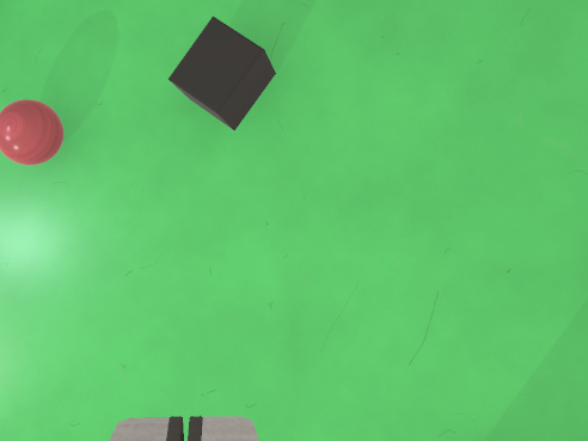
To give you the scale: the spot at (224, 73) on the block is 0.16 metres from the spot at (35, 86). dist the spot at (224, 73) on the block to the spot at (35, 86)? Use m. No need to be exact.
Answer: 0.16 metres
